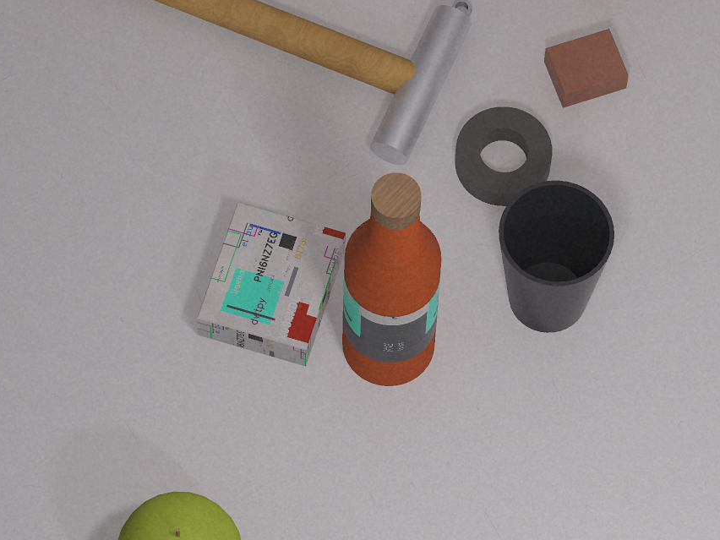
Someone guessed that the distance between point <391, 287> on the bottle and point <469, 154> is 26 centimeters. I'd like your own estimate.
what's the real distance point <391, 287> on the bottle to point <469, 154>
I get 21 centimeters.

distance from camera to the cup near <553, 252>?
The cup near <553, 252> sits about 278 centimeters away.

